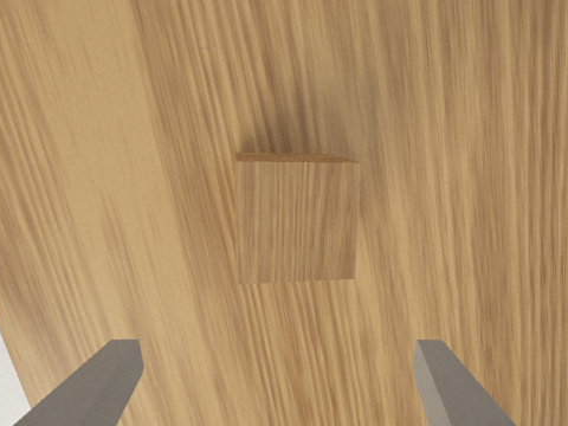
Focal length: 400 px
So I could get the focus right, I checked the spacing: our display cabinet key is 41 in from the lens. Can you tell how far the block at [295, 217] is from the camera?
It's about 7 in away.
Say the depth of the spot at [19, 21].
Depth: 8 in.
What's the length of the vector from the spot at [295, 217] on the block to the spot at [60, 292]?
Approximately 6 in.
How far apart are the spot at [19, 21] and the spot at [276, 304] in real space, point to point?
Roughly 8 in.
